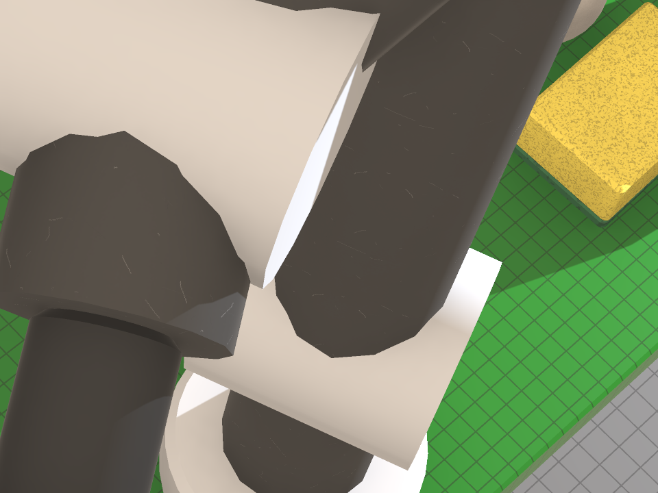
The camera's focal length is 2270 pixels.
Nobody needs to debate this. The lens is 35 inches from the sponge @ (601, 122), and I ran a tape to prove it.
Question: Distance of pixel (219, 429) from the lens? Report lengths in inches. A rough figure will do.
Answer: Approx. 32 inches.

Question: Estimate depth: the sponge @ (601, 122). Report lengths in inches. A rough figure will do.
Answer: 35 inches.

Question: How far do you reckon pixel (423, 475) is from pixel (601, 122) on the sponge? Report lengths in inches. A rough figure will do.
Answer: Approx. 7 inches.

